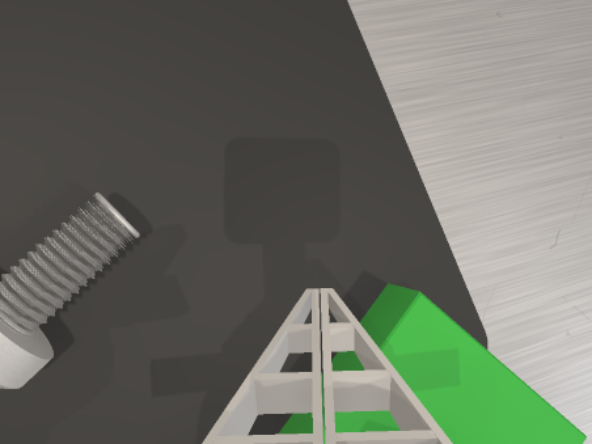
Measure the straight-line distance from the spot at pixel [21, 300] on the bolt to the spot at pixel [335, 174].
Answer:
0.117 m.
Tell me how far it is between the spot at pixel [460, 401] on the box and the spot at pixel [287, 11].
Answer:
0.158 m.
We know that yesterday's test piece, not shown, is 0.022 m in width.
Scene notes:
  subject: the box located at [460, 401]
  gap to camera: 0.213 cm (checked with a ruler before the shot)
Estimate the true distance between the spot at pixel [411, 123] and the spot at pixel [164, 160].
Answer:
0.099 m.
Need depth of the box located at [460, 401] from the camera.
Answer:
About 0.213 m, going by the photo. Is 0.213 cm a typo?
